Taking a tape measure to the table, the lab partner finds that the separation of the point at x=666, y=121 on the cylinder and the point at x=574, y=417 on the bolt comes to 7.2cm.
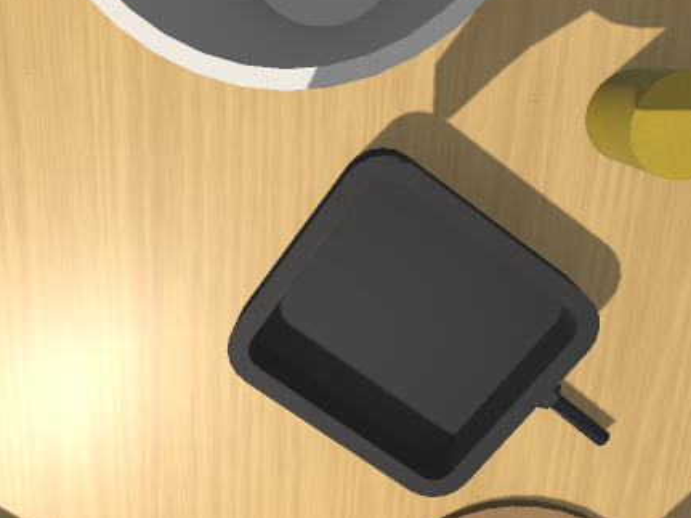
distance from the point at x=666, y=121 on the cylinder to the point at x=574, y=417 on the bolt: 7.2cm.
